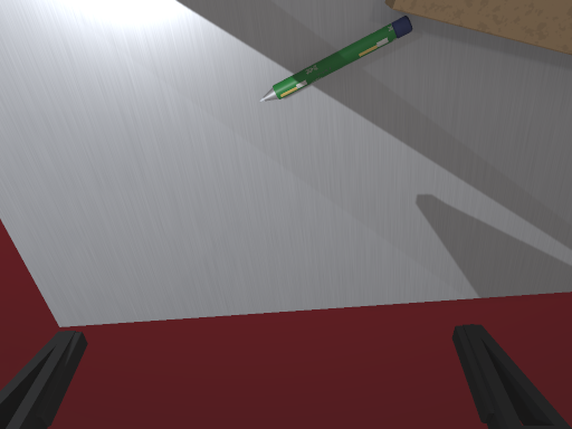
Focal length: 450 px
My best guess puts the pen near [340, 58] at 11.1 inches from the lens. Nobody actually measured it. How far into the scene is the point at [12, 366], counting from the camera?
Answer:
58.2 inches
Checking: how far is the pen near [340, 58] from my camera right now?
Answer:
11 inches
